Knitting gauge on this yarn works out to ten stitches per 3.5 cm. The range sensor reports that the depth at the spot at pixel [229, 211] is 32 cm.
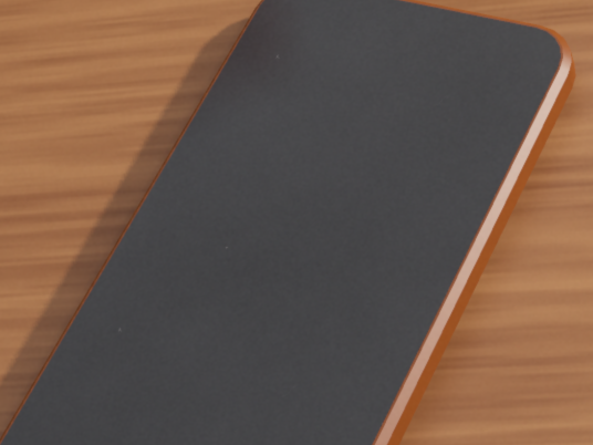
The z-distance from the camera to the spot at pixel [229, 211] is 32 cm.
